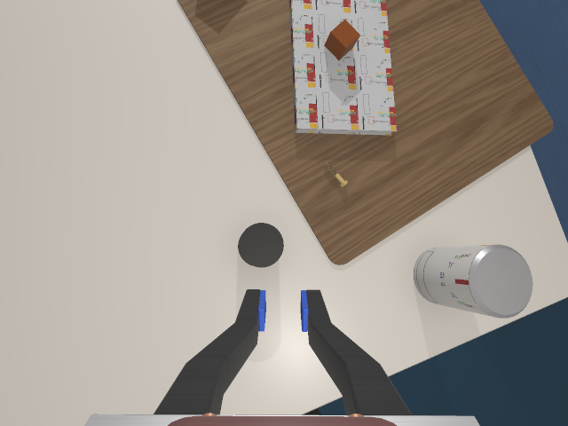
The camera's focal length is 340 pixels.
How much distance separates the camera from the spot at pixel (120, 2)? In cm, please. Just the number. 42
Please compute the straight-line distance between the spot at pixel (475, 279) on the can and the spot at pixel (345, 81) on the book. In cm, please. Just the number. 28.3
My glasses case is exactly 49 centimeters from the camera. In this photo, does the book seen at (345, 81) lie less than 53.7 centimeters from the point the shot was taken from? Yep.
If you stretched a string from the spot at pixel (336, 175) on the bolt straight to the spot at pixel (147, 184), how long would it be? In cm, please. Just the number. 23.2
